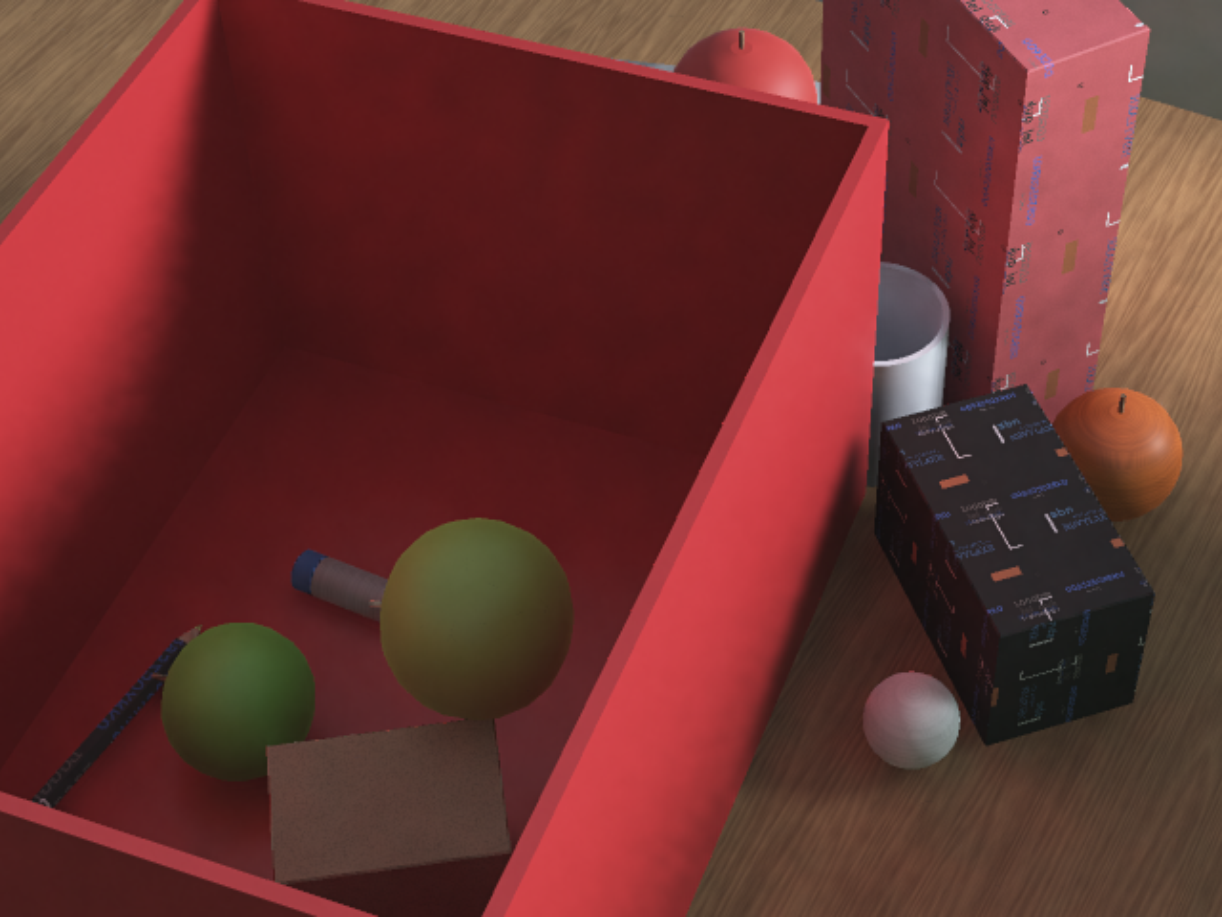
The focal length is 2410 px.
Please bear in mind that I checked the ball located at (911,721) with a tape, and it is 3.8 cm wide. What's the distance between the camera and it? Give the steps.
True span ≈ 3.8 cm, as given
Opposite edges: (877, 686), (944, 754)
Apparent span = √((944 − 877)² + (754 − 686)²) = 95 px
Distance from the camera = focal length × true span ÷ apparent span = 2410 × 3.8 ÷ 95 = 96.4 cm
